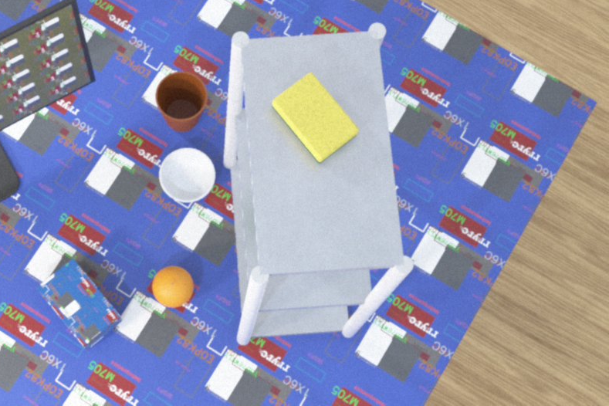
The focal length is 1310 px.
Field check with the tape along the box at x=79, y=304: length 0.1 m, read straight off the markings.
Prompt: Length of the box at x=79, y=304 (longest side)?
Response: 0.1 m

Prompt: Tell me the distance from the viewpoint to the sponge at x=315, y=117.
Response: 1.25 m

